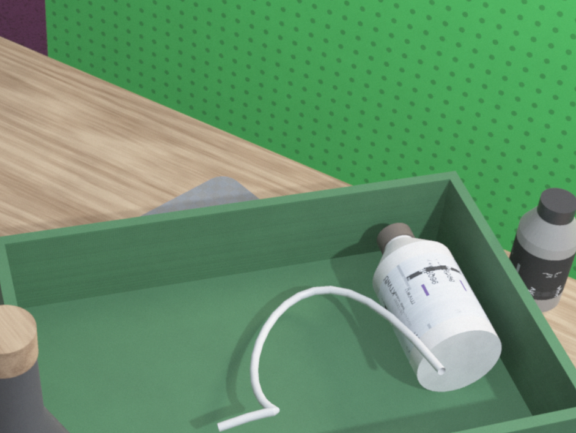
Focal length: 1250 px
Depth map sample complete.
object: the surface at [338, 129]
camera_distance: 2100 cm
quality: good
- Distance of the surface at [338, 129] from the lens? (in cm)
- It looks closer to 142.9 cm, so I'd double-check that 2100 cm.
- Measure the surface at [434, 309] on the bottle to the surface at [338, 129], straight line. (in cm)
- approximately 53.1 cm
